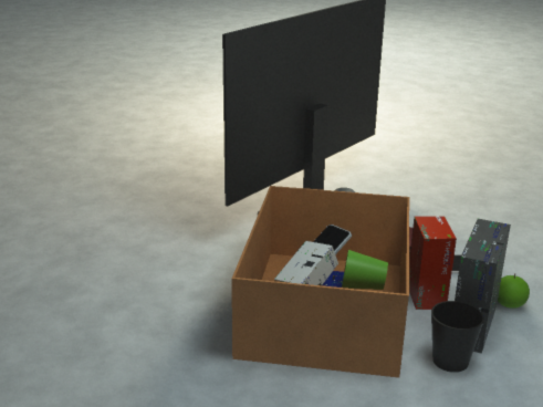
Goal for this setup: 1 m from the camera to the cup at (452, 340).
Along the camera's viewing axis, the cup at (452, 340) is 1.3 m out.
